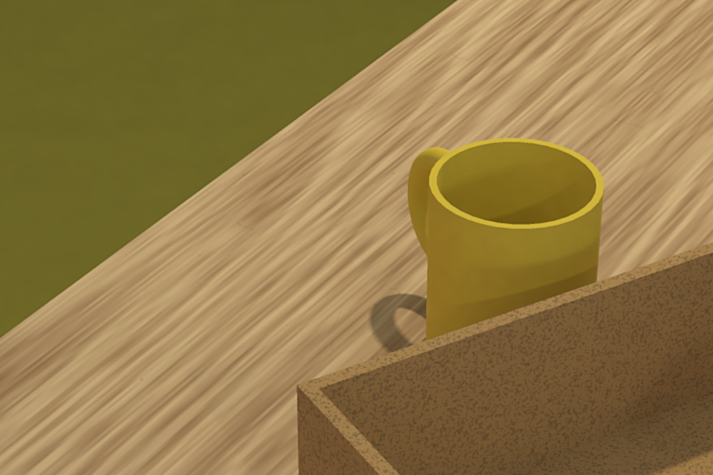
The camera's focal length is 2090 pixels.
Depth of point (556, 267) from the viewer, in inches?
Roughly 32.5 inches.
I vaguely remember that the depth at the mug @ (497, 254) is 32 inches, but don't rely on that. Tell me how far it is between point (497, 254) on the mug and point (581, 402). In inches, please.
Roughly 2.6 inches.
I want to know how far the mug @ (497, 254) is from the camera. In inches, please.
Roughly 32.3 inches.
